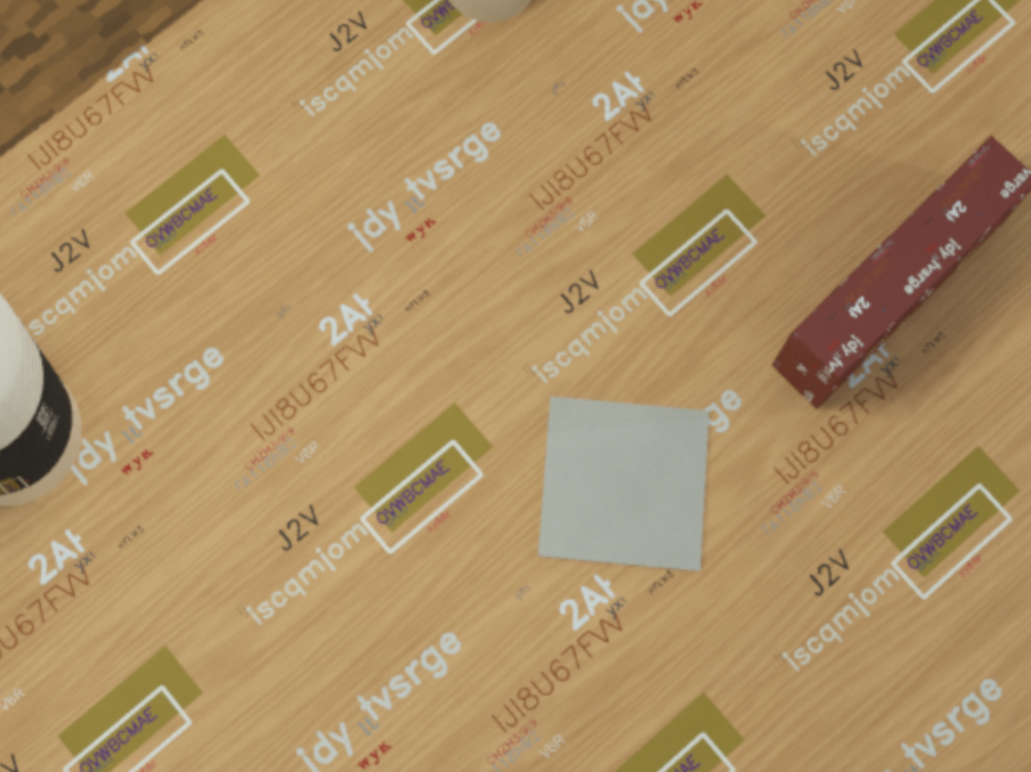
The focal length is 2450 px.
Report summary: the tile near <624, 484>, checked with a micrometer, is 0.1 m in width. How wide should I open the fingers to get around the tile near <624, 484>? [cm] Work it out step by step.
Actual size ≈ 10.0 cm, as given
So the width is 10.0 cm.
